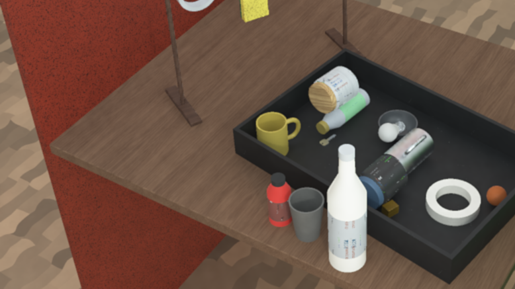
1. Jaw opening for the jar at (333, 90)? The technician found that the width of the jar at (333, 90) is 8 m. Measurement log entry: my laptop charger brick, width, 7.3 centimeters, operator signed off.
I think there's been a mix-up: it looks like 8 centimeters, not 8 m.
